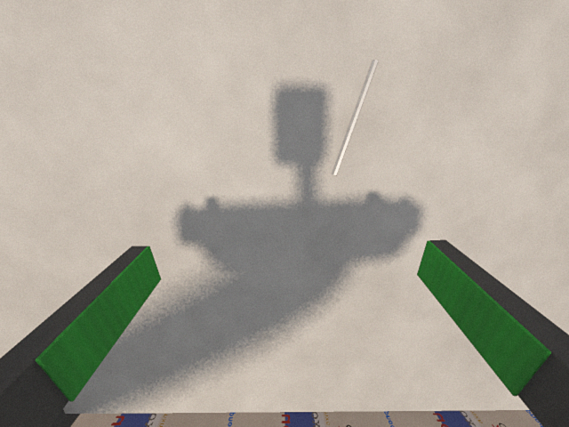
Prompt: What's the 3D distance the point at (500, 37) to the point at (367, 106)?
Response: 3.5 inches

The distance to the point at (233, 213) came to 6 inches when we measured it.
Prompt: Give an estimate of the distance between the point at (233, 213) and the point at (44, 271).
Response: 5.6 inches

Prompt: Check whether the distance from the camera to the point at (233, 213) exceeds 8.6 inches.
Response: No

